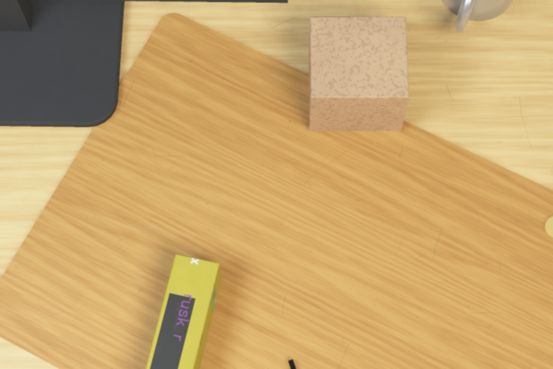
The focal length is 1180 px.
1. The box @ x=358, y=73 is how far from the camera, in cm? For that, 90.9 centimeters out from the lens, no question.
90.9
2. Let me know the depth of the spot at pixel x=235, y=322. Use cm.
91.6
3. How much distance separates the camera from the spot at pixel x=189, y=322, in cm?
87.5
